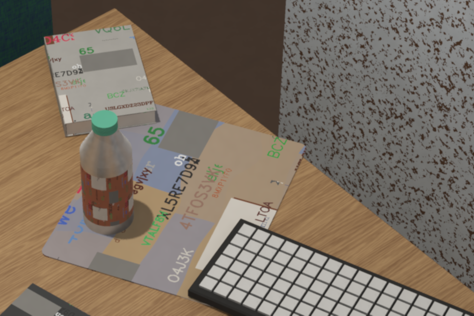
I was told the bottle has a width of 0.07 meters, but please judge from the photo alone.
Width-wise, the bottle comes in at 0.06 meters.
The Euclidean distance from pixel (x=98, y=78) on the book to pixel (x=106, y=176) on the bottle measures 0.27 meters.
